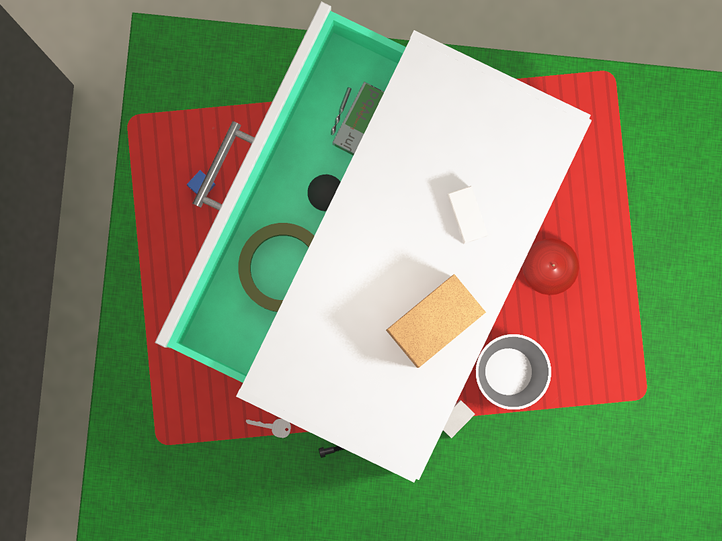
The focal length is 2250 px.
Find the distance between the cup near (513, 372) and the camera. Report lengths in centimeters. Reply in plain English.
I'd estimate 275 centimeters.
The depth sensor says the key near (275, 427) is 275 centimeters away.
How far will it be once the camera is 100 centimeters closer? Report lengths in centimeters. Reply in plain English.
It works out to 175 centimeters.
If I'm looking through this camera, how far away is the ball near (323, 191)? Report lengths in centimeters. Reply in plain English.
Depth: 258 centimeters.
